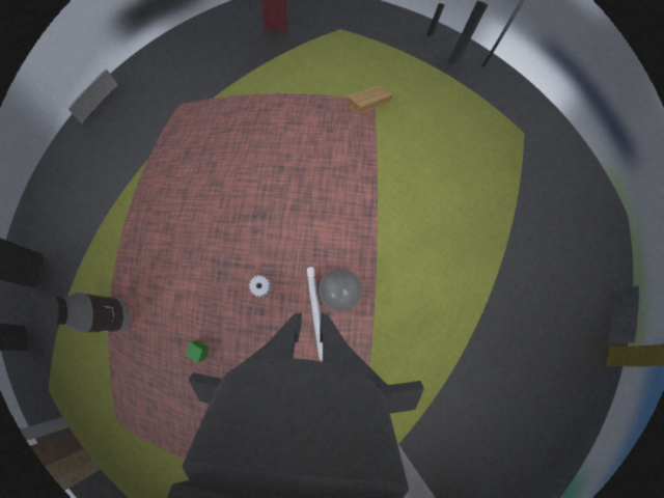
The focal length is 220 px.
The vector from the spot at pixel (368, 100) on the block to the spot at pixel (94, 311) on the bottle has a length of 47 centimeters.
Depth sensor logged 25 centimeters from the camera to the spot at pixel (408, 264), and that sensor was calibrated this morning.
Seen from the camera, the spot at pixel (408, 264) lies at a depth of 25 centimeters.
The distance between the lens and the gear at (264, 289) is 21 centimeters.
